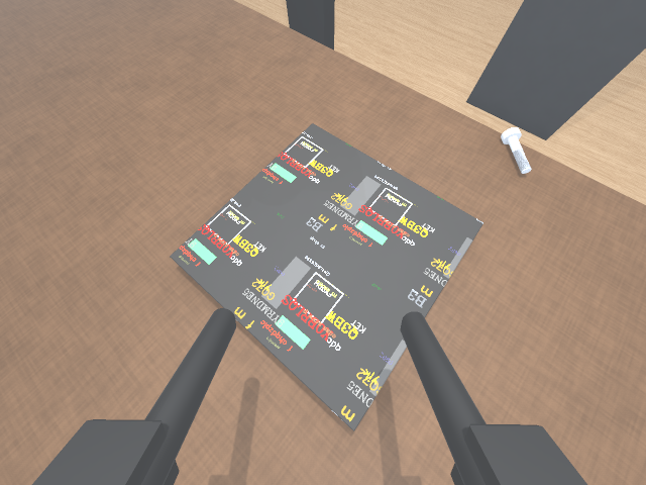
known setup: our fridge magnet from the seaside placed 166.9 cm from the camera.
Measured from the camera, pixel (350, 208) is 25.7 cm away.
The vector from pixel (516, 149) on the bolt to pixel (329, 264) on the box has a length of 27.1 cm.
